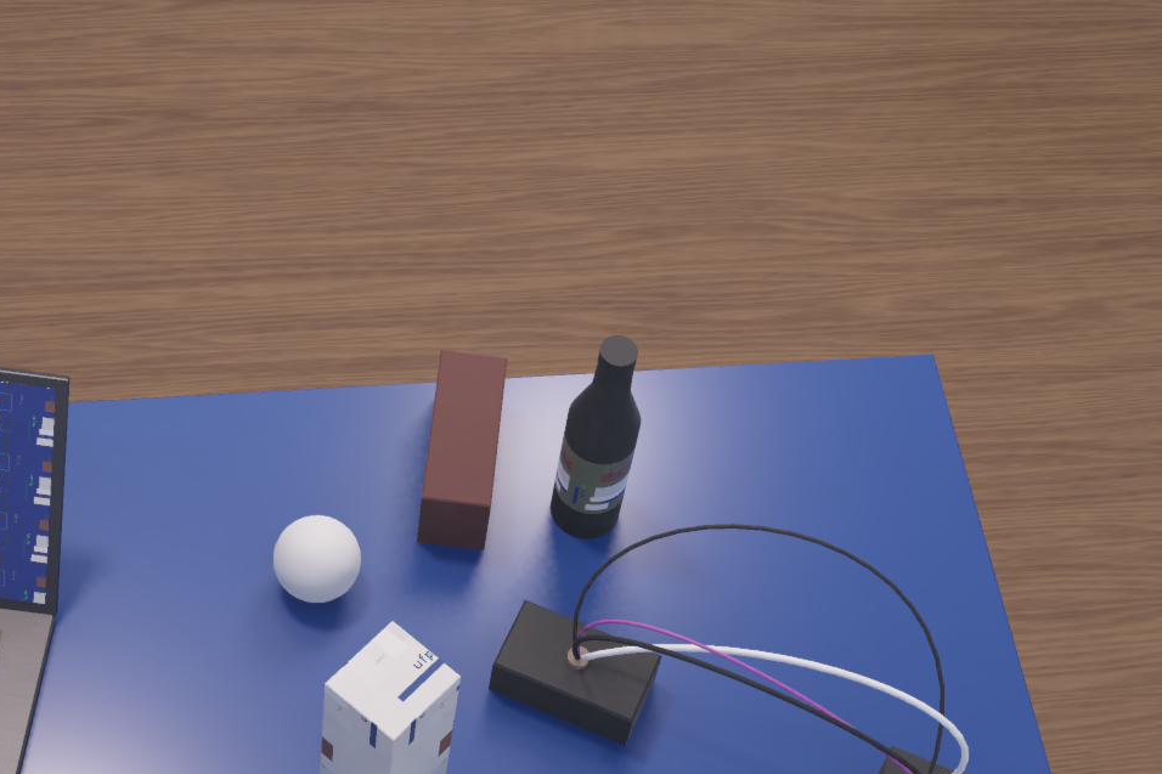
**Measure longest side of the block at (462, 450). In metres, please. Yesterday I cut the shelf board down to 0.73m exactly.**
Approximately 0.17m.

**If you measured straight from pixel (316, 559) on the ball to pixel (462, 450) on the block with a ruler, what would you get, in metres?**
Approximately 0.16m.

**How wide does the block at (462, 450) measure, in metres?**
Approximately 0.06m.

